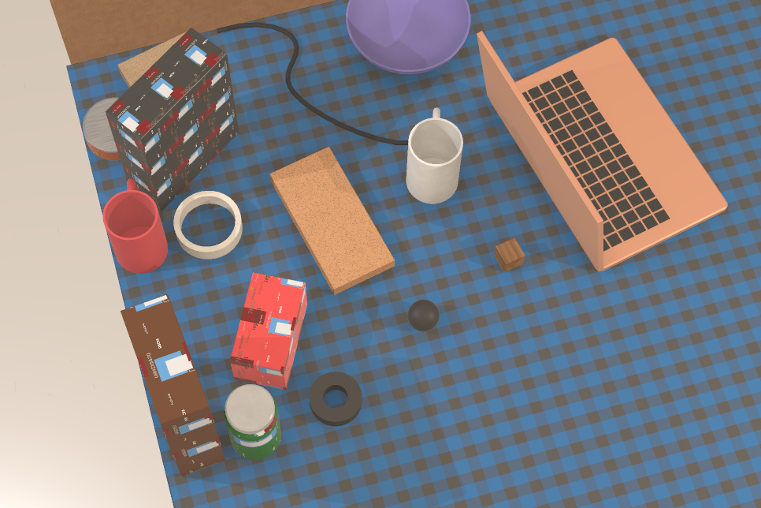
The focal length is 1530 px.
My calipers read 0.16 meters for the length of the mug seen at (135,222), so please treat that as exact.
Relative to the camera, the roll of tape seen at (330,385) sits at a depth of 2.77 meters.
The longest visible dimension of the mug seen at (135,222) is 0.16 meters.
